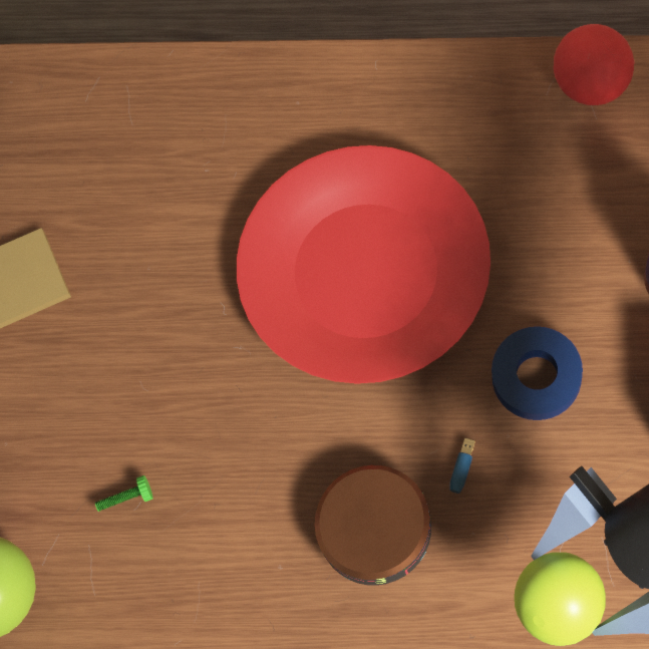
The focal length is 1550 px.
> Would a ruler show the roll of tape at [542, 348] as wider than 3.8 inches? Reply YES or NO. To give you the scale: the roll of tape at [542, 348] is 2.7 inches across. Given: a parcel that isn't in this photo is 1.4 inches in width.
NO
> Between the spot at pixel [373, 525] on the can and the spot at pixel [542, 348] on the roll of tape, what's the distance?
I get 7.3 inches.
